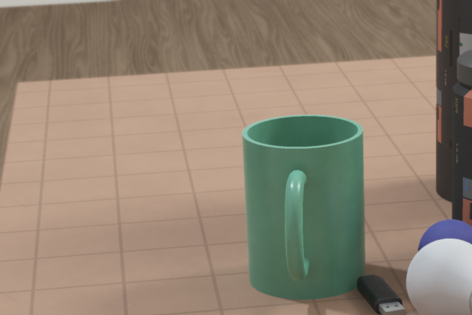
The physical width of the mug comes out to 71 mm.
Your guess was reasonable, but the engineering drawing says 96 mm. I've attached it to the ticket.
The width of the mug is 96 mm.
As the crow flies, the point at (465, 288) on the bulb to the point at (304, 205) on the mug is 154 mm.
